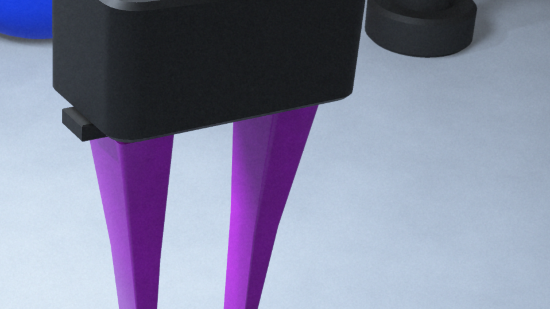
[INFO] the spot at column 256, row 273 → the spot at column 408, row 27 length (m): 0.47
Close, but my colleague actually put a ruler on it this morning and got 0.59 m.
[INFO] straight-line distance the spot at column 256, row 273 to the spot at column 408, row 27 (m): 0.59
